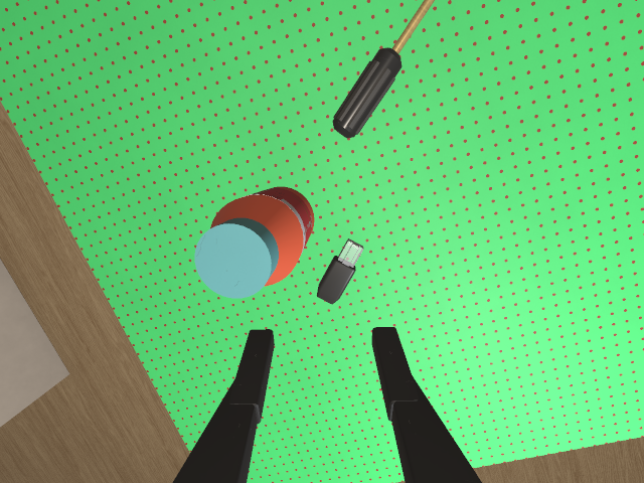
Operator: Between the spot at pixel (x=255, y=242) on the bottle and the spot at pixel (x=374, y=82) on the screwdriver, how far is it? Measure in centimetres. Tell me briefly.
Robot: I get 11.6 cm.
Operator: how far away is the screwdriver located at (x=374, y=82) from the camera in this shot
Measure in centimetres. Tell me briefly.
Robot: Depth: 16.6 cm.
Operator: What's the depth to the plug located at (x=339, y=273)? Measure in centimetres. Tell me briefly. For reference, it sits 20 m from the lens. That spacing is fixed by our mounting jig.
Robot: About 20 cm, going by the photo. Is 20 m a typo?
